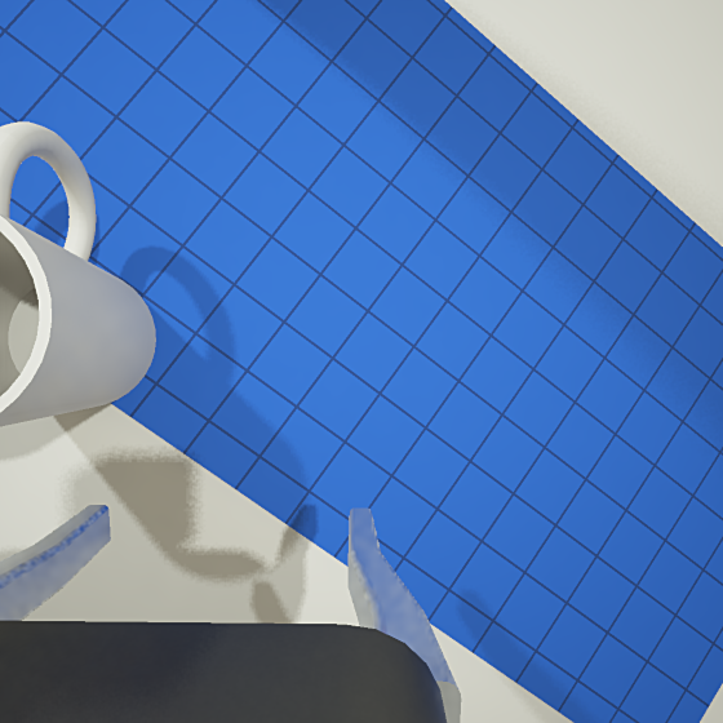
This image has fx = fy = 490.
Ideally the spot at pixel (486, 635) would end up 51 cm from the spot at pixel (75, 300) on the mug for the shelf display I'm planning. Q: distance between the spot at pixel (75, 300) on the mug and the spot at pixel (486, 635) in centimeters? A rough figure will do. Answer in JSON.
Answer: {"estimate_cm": 25}
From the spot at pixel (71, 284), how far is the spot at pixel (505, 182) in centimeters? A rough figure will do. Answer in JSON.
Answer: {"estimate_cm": 22}
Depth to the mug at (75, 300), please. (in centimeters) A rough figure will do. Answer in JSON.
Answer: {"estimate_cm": 15}
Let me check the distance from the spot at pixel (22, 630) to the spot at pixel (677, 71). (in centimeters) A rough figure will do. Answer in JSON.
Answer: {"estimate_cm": 38}
